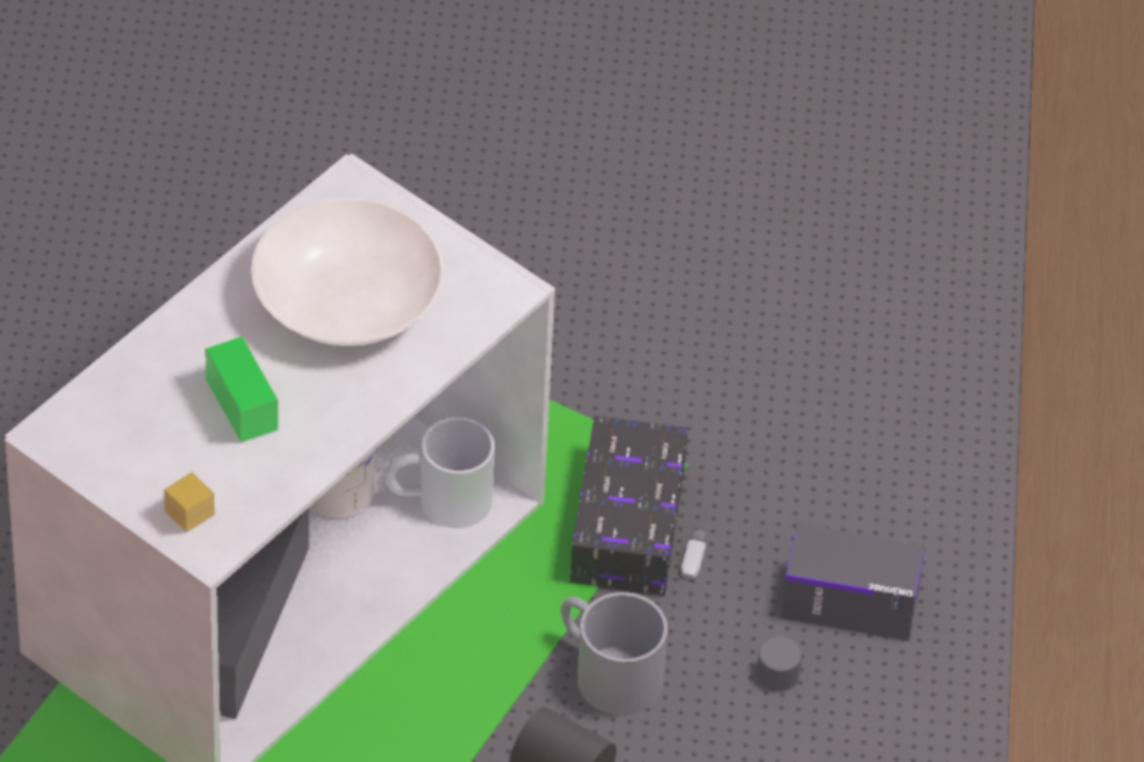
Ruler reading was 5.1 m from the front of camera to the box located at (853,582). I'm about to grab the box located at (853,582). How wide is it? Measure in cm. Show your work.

Depth = 510.0 cm (as stated)
Edge pixels: (787, 570), (917, 593)
Apparent size = sqrt((917 - 787)^2 + (593 - 570)^2) = 132 px
Focal length: about 5280 px
Real size = depth * apparent size / focal length = 510.0 * 132 / 5280 = 12.8 cm
